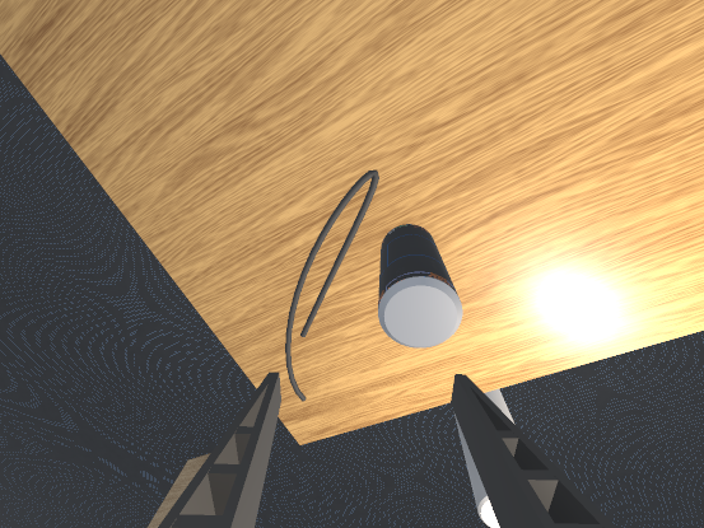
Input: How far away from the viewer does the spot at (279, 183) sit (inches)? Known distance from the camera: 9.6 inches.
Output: 9.6 inches
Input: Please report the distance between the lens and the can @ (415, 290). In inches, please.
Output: 6.1 inches
